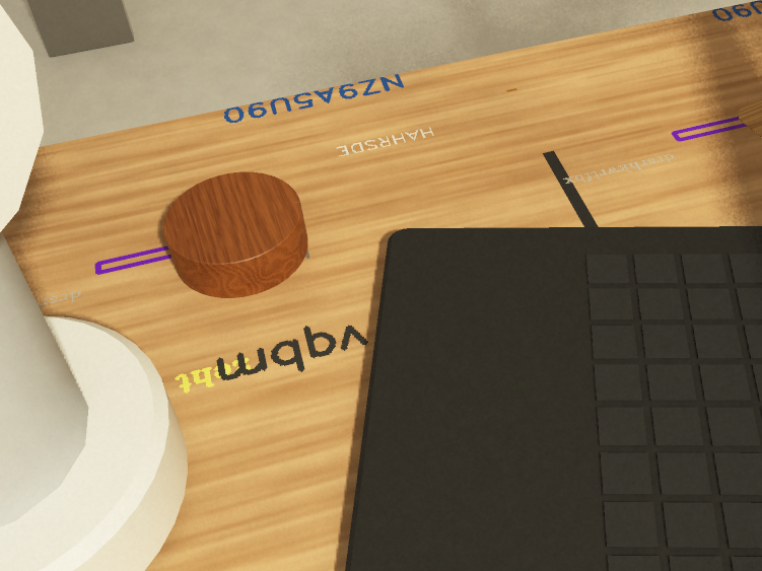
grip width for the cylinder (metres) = 0.055
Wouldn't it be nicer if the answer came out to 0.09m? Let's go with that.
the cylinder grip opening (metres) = 0.055
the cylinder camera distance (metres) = 0.416
